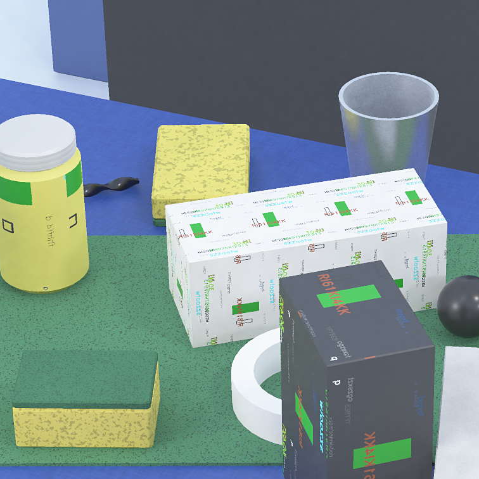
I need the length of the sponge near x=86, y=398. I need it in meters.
0.1 m.

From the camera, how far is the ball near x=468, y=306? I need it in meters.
1.47 m.

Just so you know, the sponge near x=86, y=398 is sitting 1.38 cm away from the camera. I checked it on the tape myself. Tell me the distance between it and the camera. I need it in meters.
It looks closer to 1.38 m, so I'd double-check that 1.38 cm.

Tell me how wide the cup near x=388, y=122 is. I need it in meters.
0.07 m.

